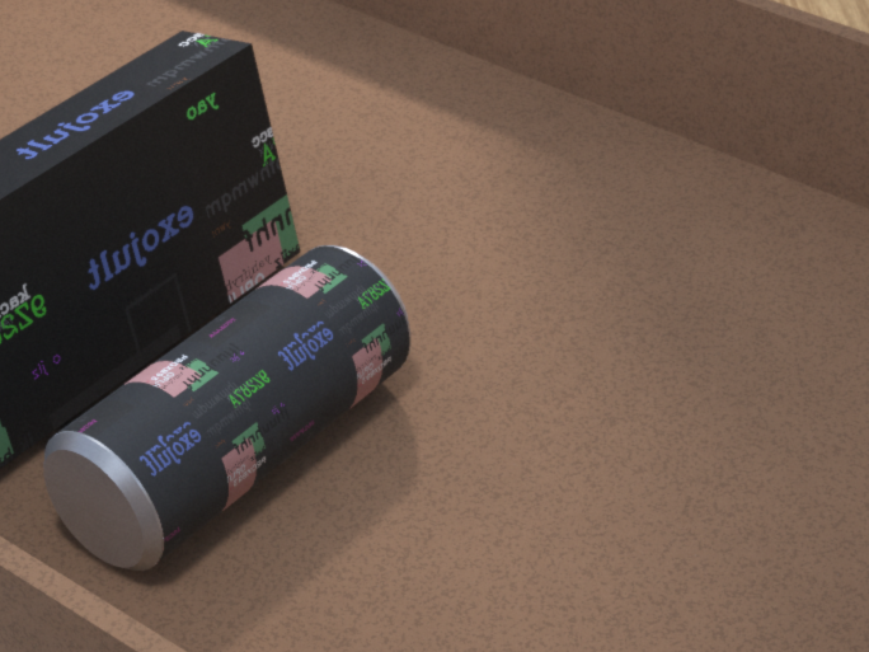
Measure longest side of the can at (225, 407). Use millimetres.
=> Approximately 139 millimeters.
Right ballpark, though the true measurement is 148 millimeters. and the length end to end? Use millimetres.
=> 148 millimeters.
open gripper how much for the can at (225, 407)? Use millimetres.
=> Approximately 55 millimeters.
